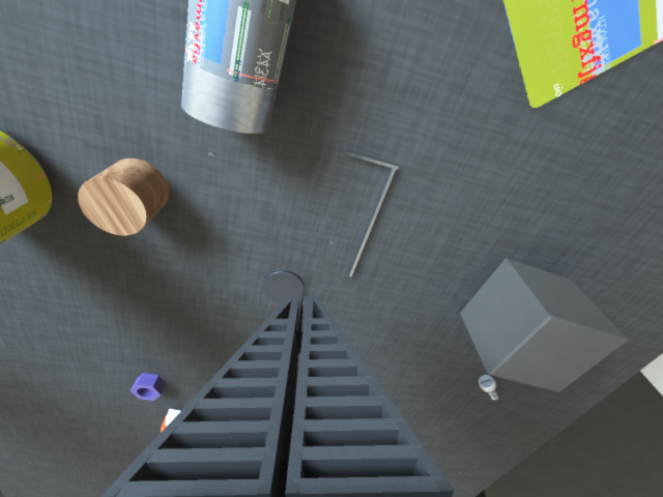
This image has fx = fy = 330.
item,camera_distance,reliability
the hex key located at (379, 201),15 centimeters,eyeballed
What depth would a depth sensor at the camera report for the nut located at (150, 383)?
24.3 centimeters
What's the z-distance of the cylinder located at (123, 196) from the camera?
13.9 centimeters
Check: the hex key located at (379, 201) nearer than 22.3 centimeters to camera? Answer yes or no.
yes
